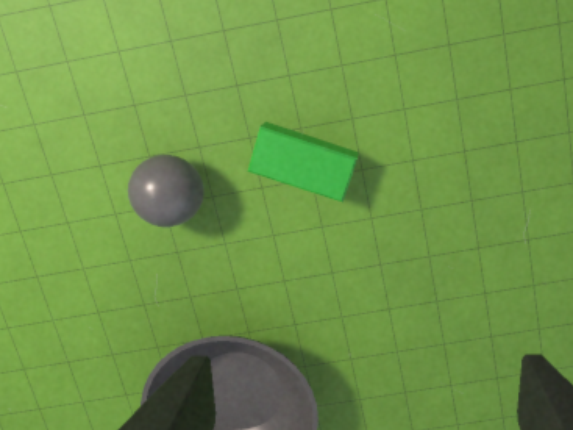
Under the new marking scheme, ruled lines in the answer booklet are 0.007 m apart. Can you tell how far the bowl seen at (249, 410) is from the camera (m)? 0.412
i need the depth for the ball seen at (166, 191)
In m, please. 0.339
